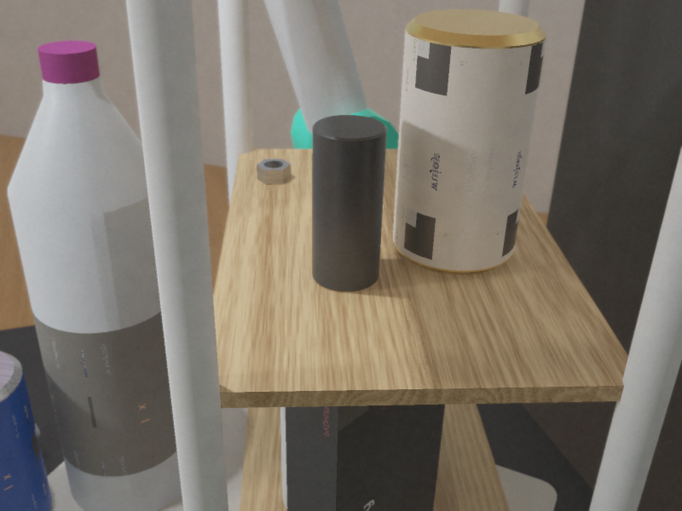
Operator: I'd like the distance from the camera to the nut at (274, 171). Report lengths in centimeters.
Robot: 48.1
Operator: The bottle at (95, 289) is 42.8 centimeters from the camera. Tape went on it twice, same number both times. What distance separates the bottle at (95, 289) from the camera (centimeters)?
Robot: 42.8
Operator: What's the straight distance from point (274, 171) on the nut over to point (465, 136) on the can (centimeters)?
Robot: 16.6
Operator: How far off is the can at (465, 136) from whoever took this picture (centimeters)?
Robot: 34.9
